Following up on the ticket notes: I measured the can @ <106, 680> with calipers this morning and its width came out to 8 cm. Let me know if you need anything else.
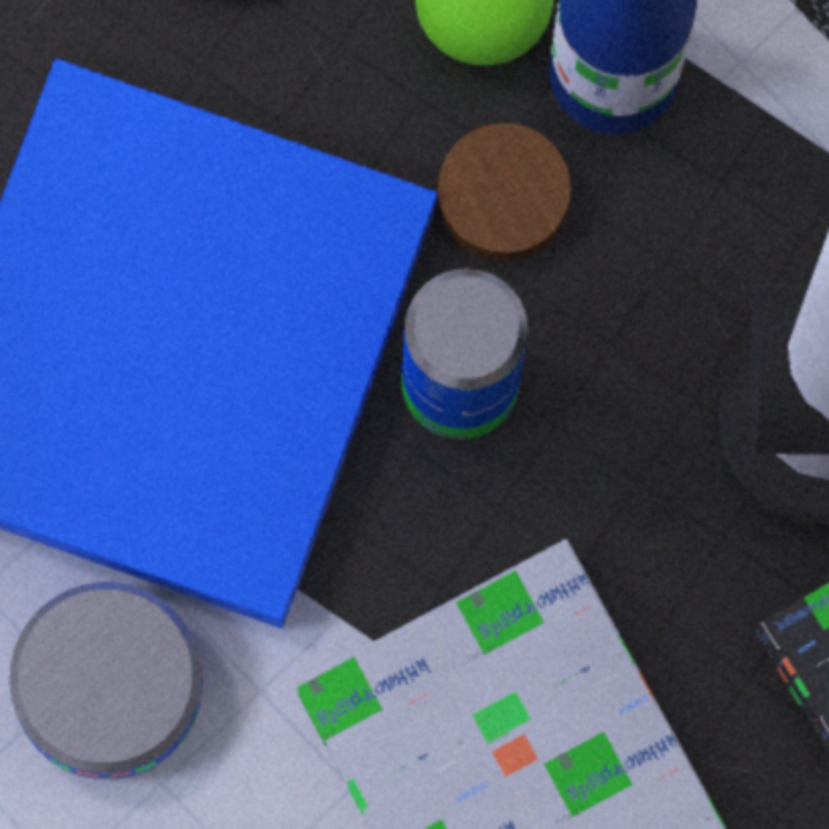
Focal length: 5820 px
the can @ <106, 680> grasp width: 8 cm
